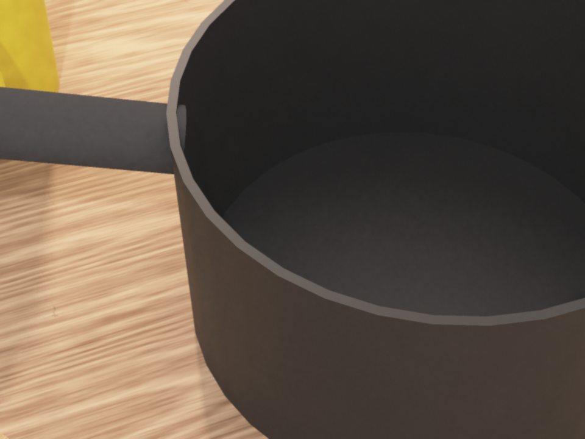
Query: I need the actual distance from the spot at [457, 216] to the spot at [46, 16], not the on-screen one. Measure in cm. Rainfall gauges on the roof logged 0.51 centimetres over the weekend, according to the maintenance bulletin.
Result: 18.4 centimetres
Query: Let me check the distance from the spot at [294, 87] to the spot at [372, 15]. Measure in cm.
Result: 4 centimetres
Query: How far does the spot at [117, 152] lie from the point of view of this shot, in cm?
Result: 36 centimetres
